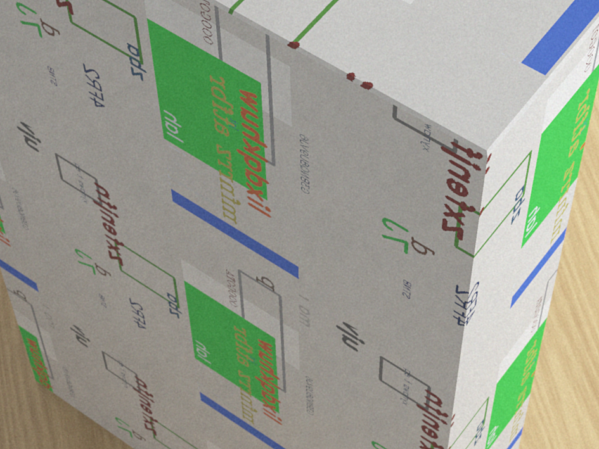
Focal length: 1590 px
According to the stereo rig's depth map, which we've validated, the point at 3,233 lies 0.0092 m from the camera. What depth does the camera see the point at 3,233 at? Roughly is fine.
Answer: About 0.56 m, going by the photo. Is 0.0092 m a typo?
